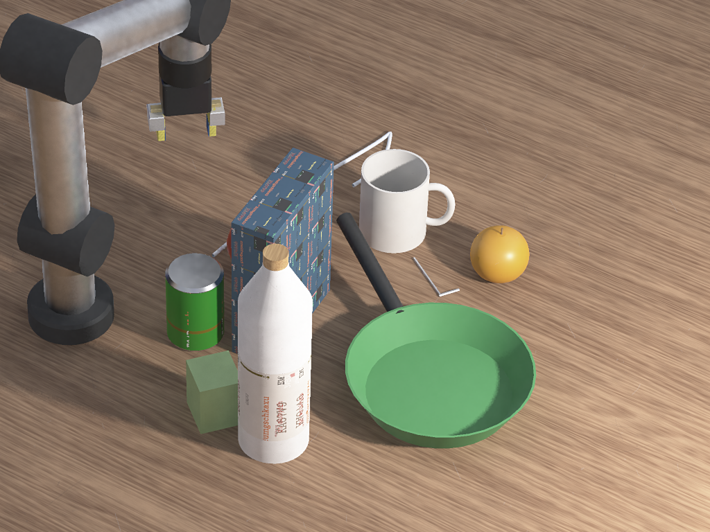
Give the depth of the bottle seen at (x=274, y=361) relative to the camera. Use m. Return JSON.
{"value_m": 3}
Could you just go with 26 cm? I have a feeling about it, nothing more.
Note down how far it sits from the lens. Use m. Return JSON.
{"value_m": 3}
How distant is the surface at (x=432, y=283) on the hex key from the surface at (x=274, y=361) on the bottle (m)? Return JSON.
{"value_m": 0.42}
